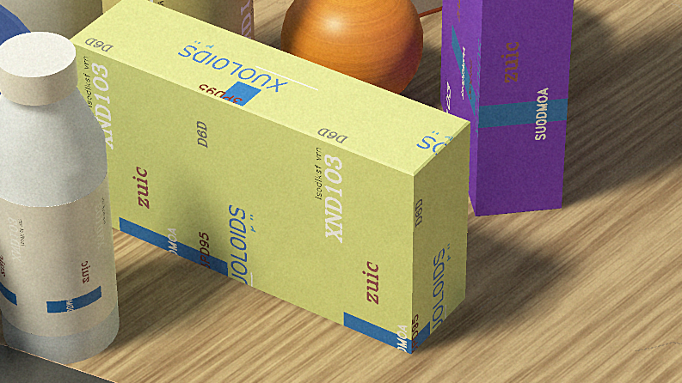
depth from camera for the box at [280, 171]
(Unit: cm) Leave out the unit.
102.1
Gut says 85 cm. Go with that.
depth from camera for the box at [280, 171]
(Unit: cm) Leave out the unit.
102.1
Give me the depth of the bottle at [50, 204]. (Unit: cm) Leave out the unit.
98.3
